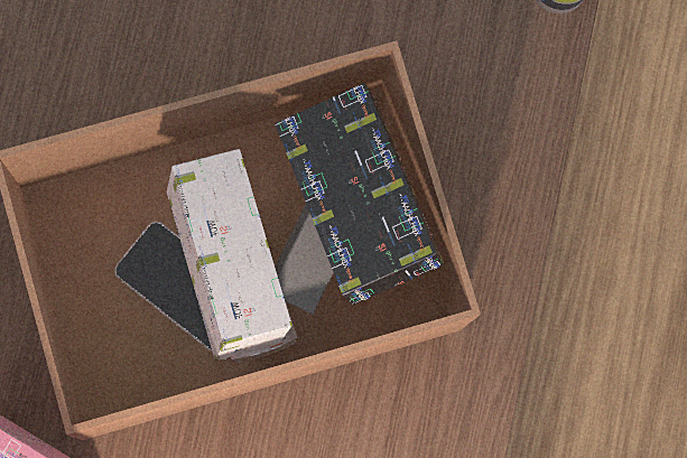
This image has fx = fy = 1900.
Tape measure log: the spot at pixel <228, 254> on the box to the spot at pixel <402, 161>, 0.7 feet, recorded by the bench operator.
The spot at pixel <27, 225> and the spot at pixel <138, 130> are 0.4 feet apart.
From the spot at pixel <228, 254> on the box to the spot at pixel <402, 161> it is 0.7 feet.
